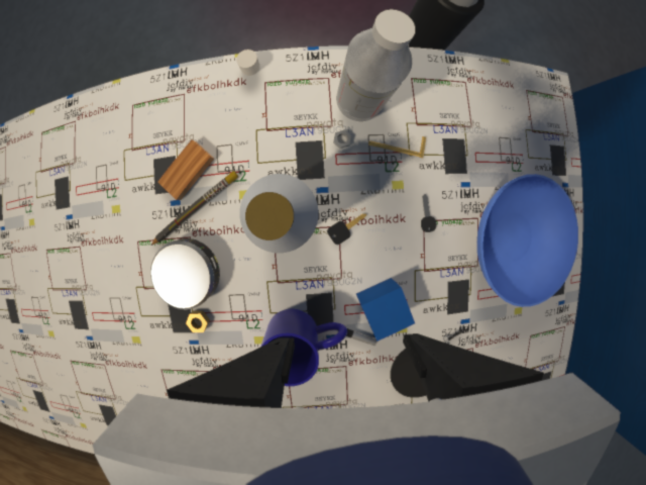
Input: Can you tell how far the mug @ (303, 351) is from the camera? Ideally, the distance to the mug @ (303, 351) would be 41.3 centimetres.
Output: 40.7 centimetres
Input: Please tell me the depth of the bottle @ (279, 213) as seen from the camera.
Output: 19.6 centimetres
